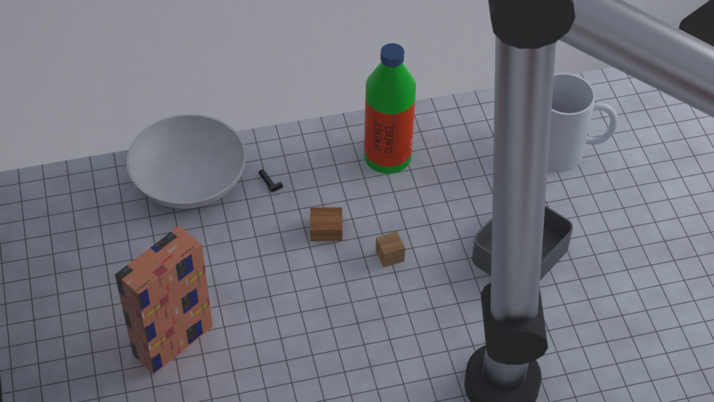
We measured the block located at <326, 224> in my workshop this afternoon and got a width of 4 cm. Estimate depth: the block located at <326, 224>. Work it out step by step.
Physical span: about 4.0 cm, as given
Edges: (310, 224), (341, 224)
Span in the image = 341 - 310 = 31 px
Focal length: about 1290 px
Depth = focal length * physical span / span in the image = 1290 * 4.0 / 31 = 166.5 cm
